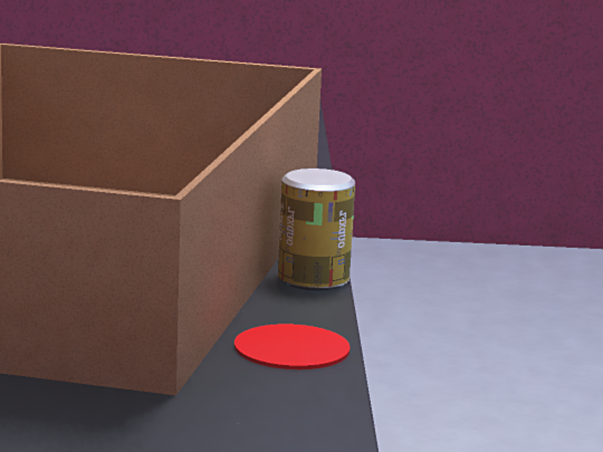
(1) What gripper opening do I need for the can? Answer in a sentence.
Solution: I'd say 0.07 m.
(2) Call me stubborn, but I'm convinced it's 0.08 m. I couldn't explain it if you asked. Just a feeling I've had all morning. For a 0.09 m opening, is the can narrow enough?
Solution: yep
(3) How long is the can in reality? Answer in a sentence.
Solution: That's around 0.12 m.
